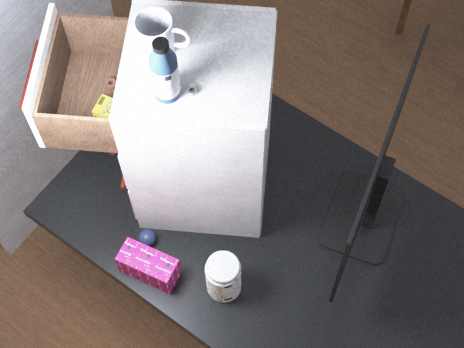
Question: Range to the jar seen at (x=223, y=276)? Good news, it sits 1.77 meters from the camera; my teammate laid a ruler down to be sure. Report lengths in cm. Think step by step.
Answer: Distance = 177.0 cm (as stated)
Answer: 177.0 cm
